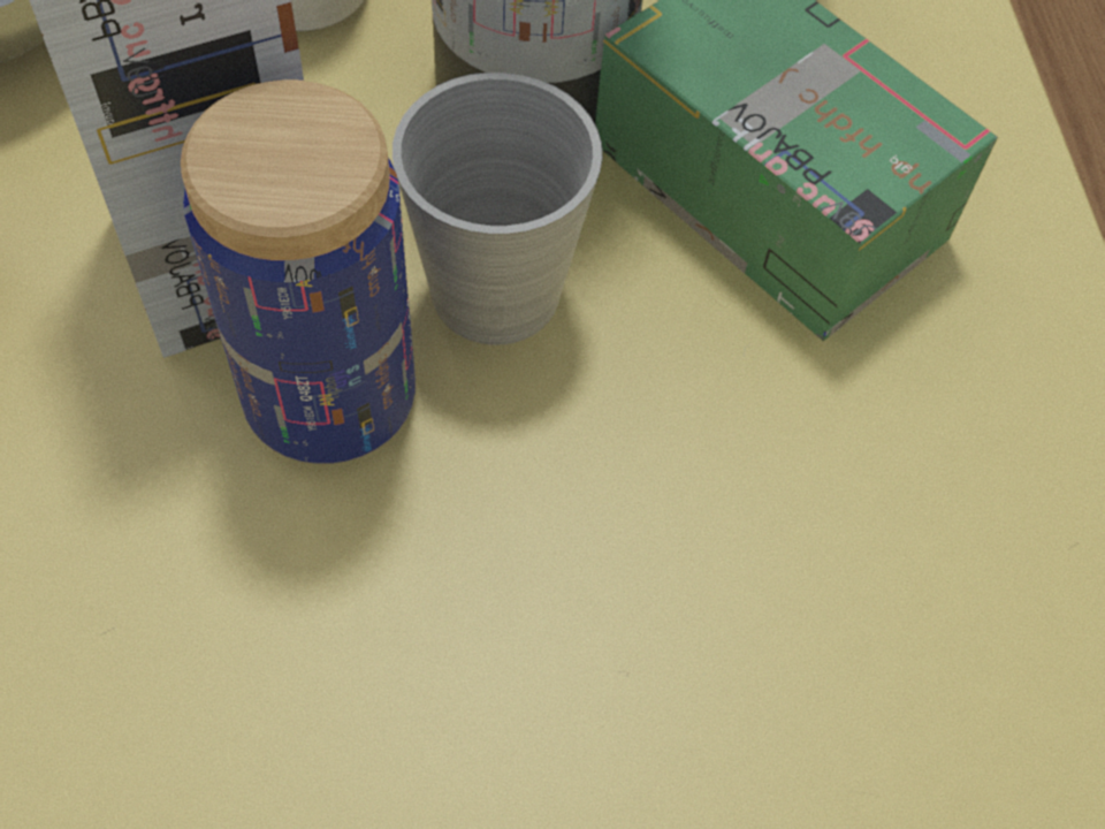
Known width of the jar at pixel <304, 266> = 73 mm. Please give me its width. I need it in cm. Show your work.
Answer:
Real size = 7.3 cm (as stated)
Answer: 7.3 cm
